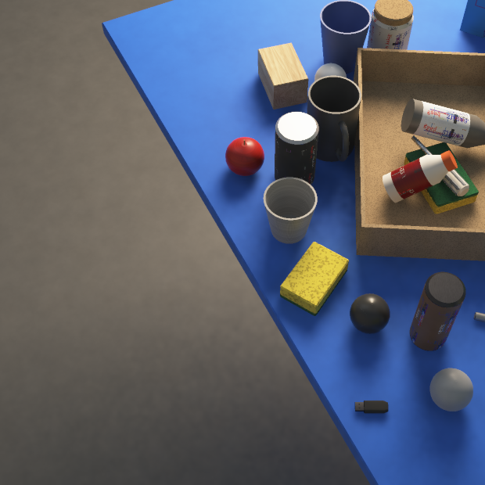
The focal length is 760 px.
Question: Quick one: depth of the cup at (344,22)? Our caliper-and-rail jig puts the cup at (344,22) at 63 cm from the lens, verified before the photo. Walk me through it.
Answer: Distance = 63.0 cm (given)
No estimate is needed, so the answer is 63.0 cm.
